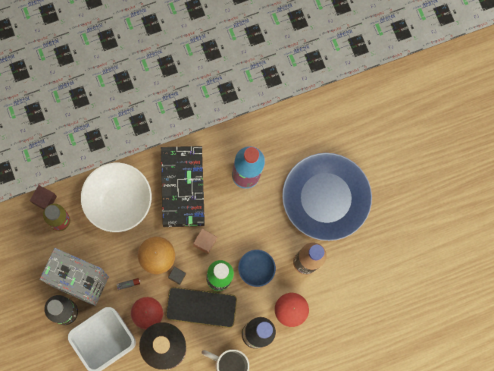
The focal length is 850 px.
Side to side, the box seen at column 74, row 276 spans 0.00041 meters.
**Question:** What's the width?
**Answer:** I think there's been a mix-up: it looks like 0.07 meters, not 0.00041 meters.

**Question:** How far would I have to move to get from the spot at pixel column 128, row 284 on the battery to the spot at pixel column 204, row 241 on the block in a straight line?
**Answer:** It's about 0.19 meters.

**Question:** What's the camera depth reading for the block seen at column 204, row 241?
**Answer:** About 1.83 meters from the camera.

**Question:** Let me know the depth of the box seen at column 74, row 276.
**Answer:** It's 1.69 meters away.

